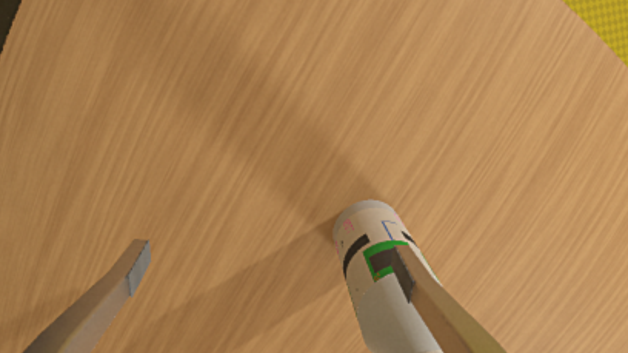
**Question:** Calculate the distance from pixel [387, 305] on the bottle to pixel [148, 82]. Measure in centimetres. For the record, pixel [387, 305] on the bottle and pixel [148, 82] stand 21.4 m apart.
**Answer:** About 21.4 cm, going by the photo. Is 21.4 m a typo?

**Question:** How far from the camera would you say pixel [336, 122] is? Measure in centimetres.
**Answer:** 32.4 cm

